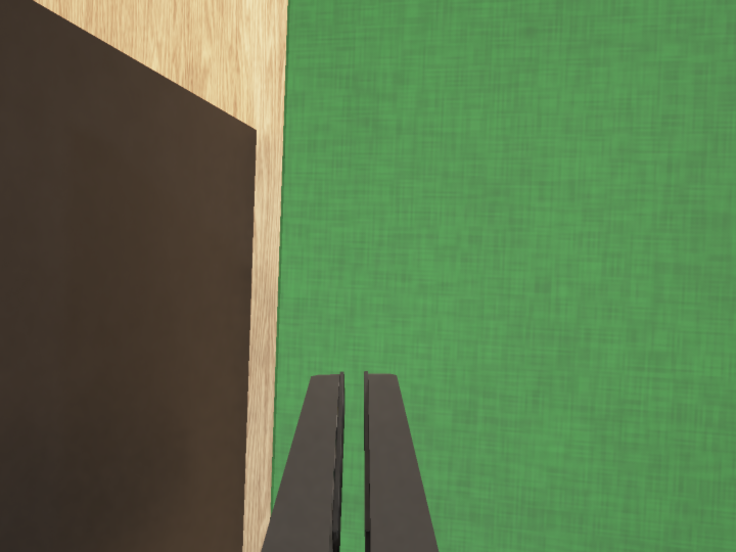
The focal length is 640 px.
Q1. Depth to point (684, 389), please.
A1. approximately 26.5 cm

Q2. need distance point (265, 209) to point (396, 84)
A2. approximately 88.8 cm

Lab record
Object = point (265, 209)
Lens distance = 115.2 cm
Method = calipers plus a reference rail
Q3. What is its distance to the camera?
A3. 115.2 cm

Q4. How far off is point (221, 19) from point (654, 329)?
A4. approximately 109.3 cm

